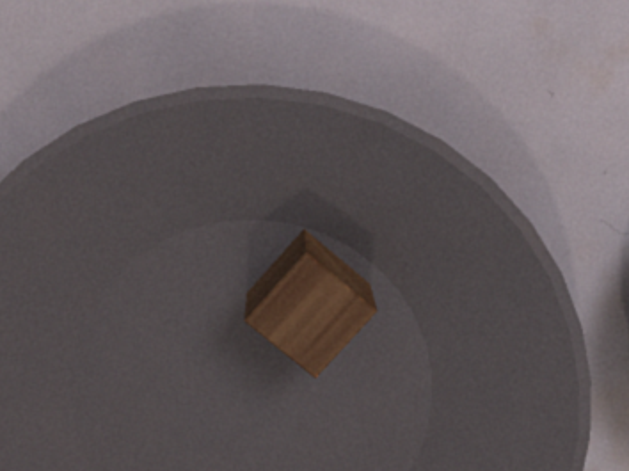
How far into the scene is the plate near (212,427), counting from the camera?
About 28.9 centimetres.
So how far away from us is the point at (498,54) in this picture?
About 27 centimetres.
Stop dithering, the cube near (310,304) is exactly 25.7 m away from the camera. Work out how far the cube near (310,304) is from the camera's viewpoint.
It looks closer to 25.7 centimetres, so I'd double-check that 25.7 m.
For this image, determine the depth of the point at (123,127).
About 24.9 centimetres.
